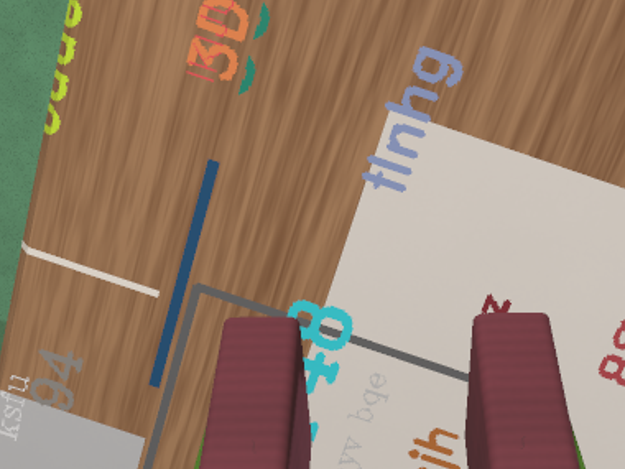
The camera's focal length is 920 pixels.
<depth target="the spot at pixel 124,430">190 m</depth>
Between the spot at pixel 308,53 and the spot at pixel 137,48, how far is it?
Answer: 29 mm
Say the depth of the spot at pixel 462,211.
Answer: 159 mm
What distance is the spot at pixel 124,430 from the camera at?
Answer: I think there's been a mix-up: it looks like 186 mm, not 190 m.
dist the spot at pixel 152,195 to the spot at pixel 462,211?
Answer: 56 mm
